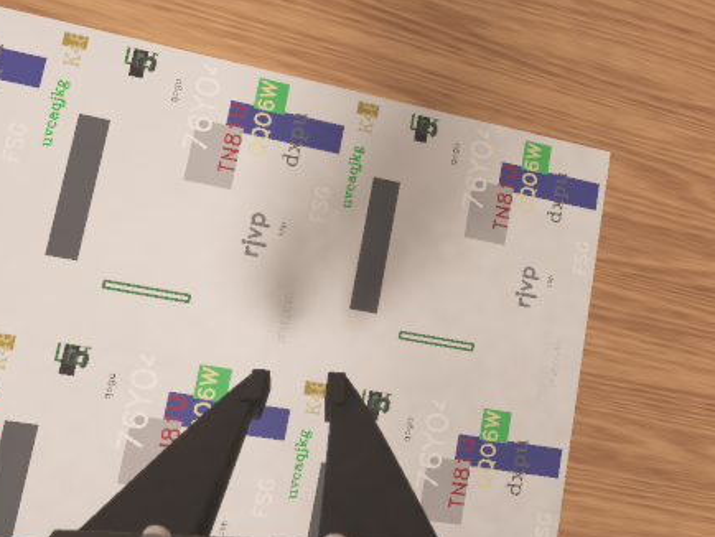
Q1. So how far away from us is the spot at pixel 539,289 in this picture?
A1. Roughly 16.4cm

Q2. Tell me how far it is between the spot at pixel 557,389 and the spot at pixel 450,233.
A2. Roughly 8.9cm

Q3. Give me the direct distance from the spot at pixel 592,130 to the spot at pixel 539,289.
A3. Roughly 8.3cm

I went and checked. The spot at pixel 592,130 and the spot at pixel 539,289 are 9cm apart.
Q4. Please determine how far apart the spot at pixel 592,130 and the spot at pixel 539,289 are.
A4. 9cm

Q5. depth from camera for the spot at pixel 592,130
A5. Roughly 18.3cm

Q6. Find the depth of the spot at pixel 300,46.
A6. Roughly 16.1cm

